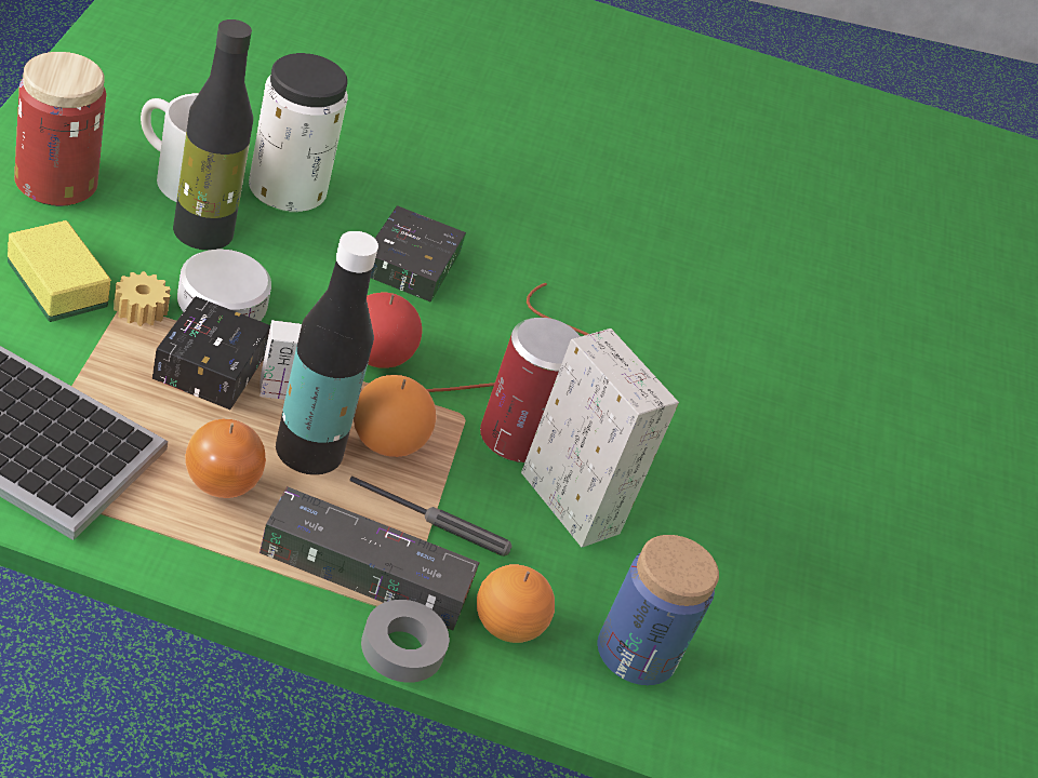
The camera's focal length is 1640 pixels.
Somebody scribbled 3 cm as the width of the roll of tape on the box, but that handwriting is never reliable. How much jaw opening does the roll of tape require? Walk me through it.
Depth ≈ 126.5 cm
Endpoints: (364, 627), (444, 654)
Size in the image = sqrt((444 - 364)^2 + (654 - 627)^2) = 84 px
Real size = depth * size in the image / focal length = 126.5 * 84 / 1640 = 6.5 cm
